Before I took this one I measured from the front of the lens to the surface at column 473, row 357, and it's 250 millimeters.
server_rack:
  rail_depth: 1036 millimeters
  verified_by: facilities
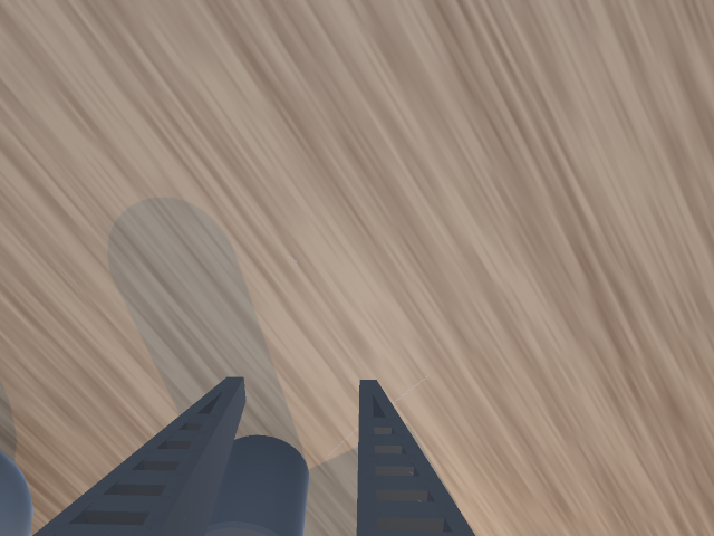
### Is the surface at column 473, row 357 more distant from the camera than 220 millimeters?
Yes

